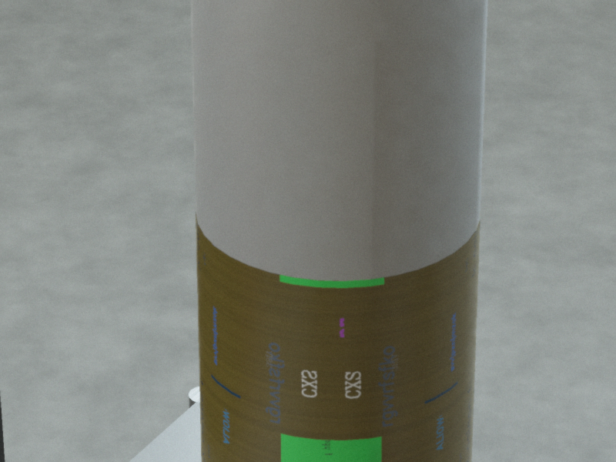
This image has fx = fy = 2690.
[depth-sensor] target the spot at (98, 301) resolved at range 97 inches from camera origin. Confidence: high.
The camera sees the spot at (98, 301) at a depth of 97 inches.
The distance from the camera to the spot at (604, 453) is 88 inches.
